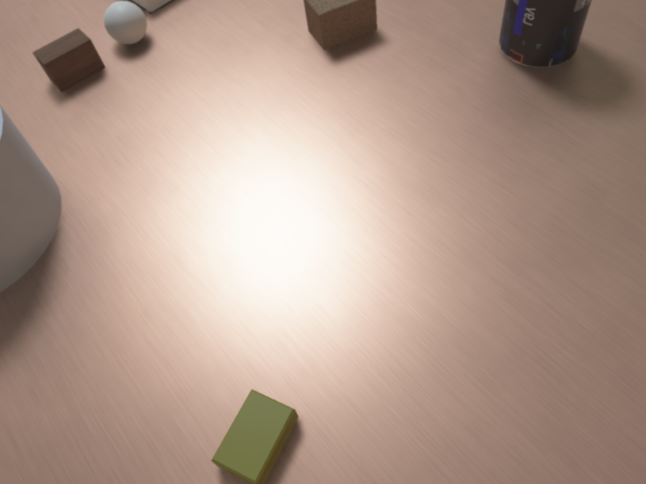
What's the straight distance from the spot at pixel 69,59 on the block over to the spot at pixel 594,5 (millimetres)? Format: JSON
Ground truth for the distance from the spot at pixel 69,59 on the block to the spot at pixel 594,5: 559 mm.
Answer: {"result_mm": 559}
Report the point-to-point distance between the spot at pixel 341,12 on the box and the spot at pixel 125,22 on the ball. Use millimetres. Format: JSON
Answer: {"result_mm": 233}
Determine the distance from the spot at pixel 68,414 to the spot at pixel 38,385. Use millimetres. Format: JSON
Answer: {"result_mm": 37}
